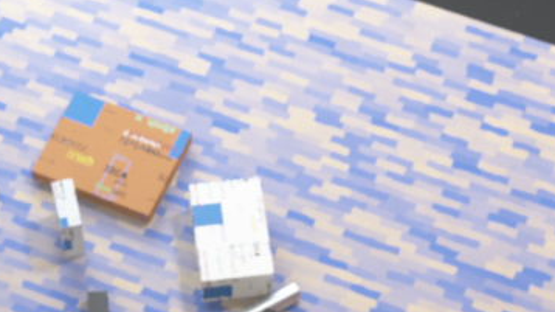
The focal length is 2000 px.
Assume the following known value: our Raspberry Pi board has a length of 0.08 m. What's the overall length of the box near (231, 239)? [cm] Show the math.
Distance ≈ 282.3 cm
Edge pixels: (224, 182), (239, 297)
Span in the image = √((239 - 224)² + (297 - 182)²) = 116 px
Actual span = distance × span in the image / focal length = 282.3 × 116 / 2000 = 16.4 cm
